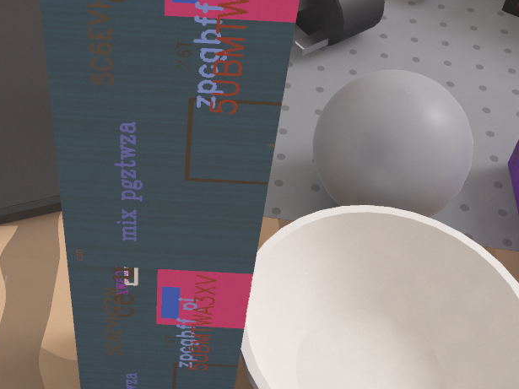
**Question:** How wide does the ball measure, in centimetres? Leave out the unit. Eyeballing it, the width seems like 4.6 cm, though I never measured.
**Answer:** 5.4

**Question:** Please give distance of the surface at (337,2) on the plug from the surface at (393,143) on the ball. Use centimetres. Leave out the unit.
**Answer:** 10.7

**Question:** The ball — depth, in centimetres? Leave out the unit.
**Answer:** 27.9

